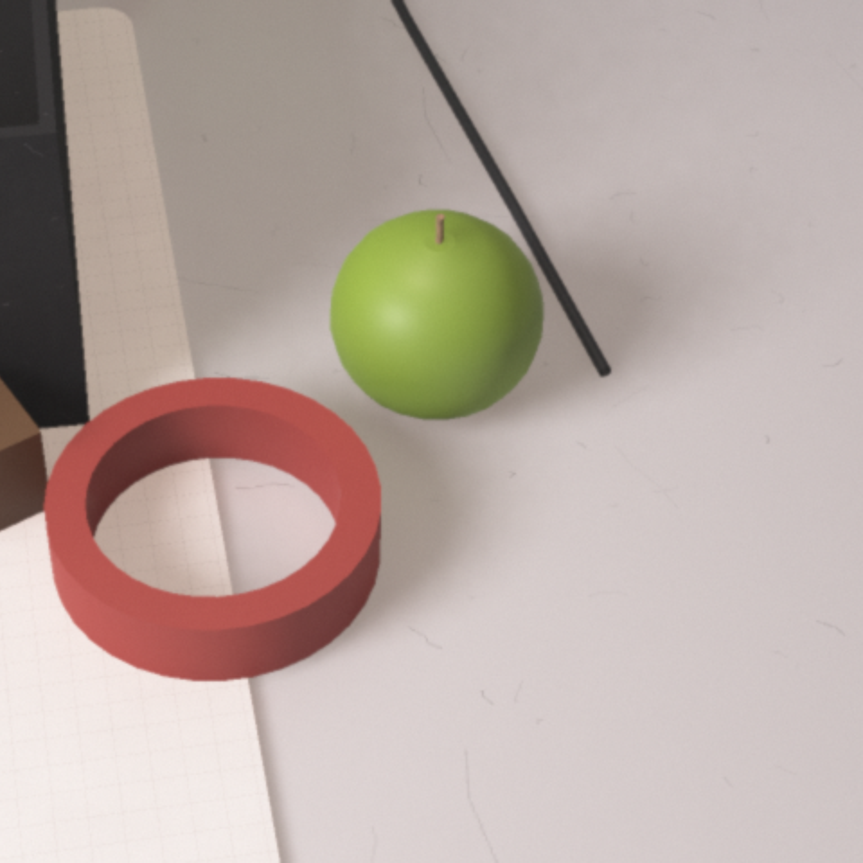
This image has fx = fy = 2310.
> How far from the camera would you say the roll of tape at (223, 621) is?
Depth: 654mm.
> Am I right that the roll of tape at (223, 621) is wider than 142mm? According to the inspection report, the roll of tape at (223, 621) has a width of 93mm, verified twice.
no
